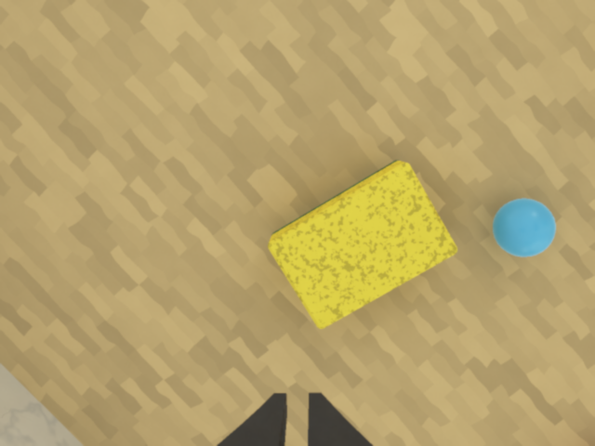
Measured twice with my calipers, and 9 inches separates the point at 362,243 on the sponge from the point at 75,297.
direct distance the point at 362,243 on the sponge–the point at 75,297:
9 inches
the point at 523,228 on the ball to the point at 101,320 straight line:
13 inches
